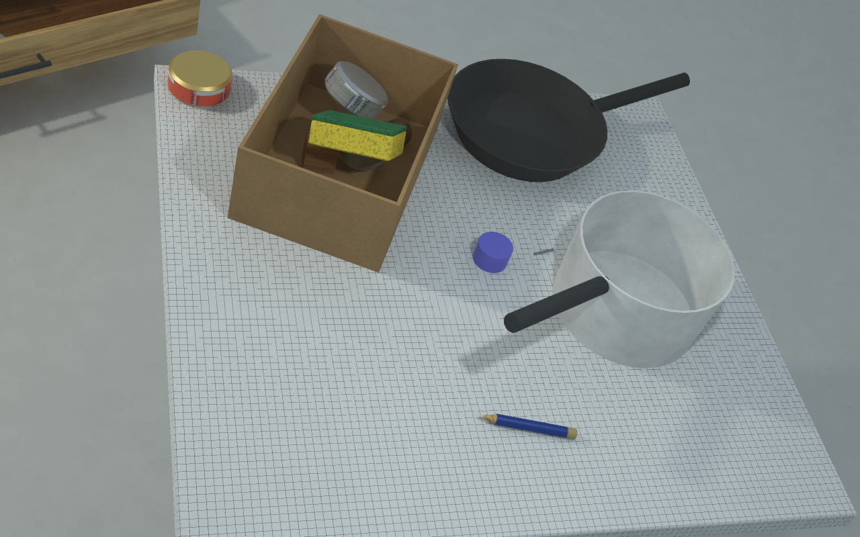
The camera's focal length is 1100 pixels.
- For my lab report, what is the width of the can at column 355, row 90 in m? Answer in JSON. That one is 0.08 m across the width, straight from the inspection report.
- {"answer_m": 0.08}
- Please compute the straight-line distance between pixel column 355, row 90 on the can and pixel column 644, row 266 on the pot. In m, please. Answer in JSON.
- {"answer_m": 0.43}
